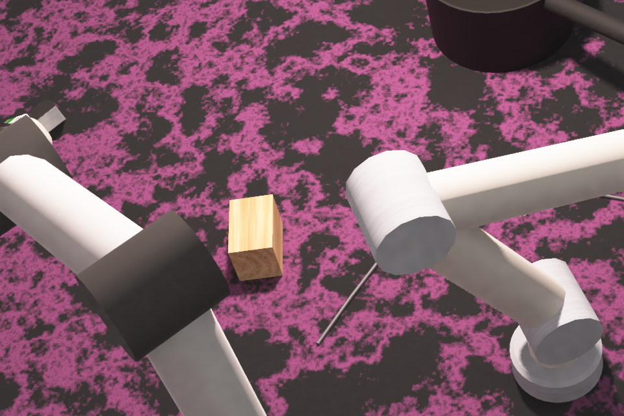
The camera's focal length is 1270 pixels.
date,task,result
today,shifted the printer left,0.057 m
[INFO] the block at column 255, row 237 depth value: 1.3 m.
